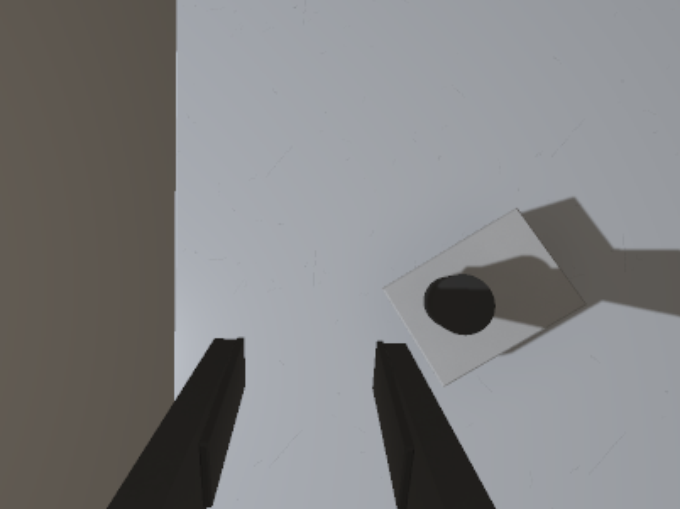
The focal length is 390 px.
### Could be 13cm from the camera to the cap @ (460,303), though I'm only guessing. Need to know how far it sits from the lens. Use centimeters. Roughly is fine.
16cm.

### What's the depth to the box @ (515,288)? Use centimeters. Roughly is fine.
19cm.

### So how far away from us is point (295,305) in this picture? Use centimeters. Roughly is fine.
24cm.

